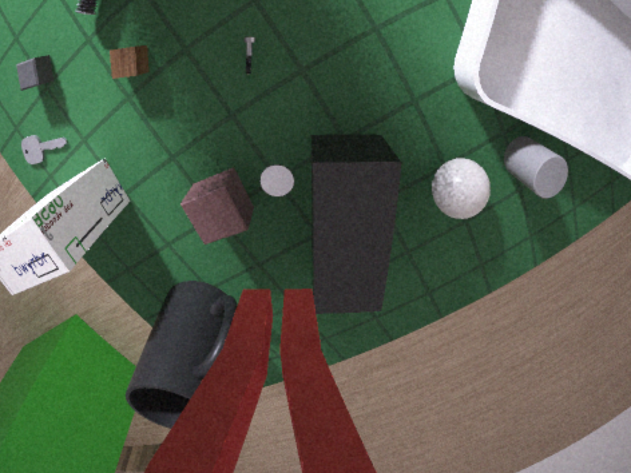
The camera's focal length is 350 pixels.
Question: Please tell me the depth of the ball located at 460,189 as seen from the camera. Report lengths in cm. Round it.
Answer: That's 21 centimetres.

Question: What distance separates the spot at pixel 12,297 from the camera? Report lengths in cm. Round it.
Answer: It's about 119 centimetres away.

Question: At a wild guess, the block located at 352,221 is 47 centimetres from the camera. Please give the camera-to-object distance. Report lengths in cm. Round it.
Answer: It's about 20 centimetres away.

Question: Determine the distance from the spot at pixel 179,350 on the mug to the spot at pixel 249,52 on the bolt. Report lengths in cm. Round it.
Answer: They're about 21 centimetres apart.

